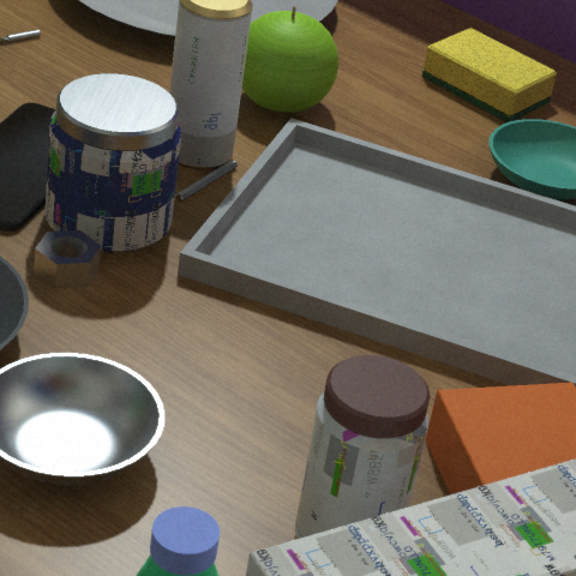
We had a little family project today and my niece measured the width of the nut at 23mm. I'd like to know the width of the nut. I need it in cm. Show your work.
Actual size: about 2.3 cm, as given
Answer: 2.3 cm
